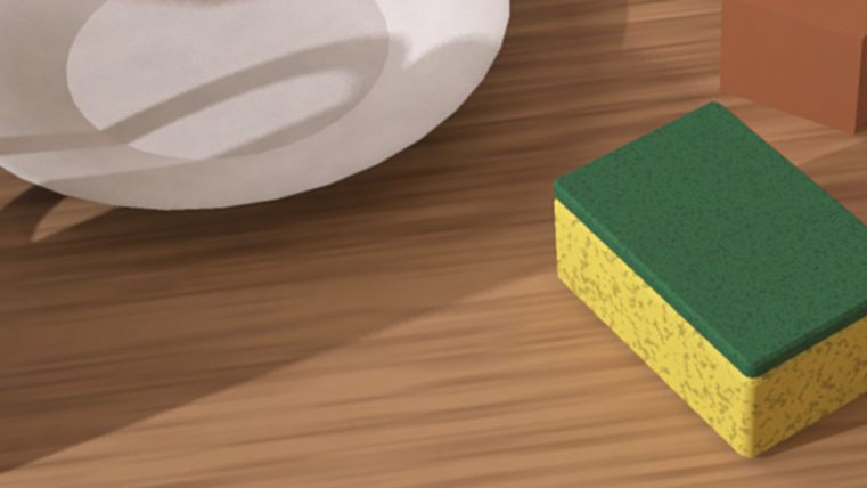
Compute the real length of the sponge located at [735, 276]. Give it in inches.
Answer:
3.8 inches or so.
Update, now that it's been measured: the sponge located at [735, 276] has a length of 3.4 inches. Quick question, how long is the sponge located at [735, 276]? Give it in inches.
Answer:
3.4 inches end to end.
